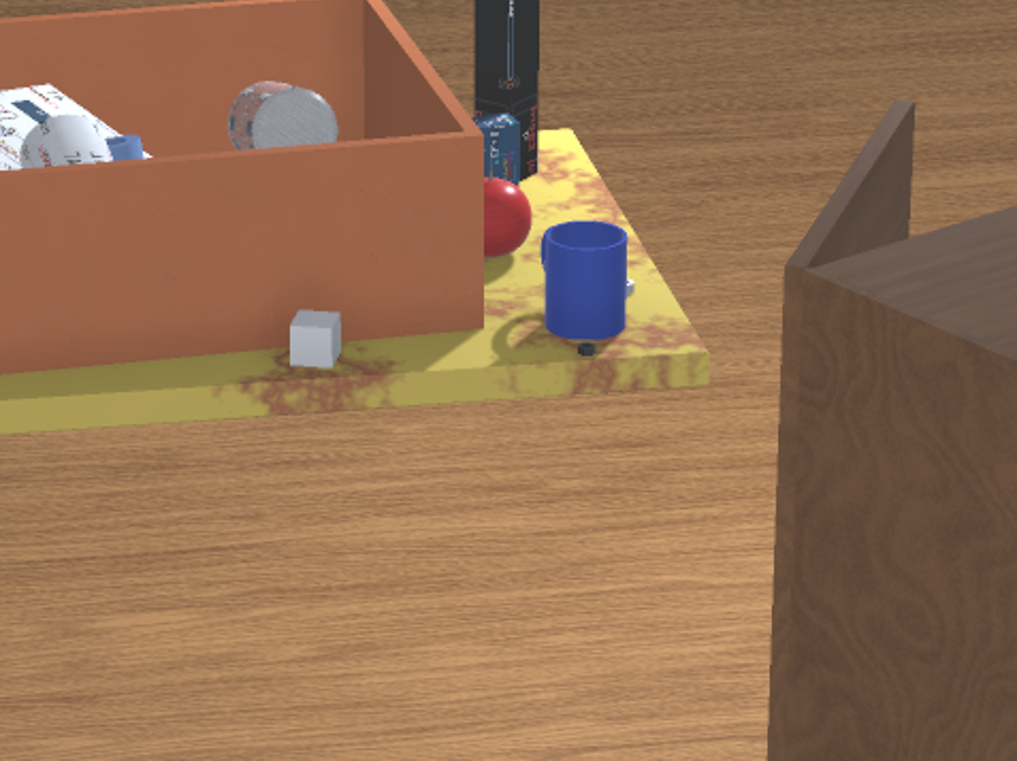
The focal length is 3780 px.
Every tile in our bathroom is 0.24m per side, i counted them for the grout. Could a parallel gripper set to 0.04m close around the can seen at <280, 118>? no
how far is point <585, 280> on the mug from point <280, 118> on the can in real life 0.3m
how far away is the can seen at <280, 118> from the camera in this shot 3.18m
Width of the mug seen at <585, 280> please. 0.06m
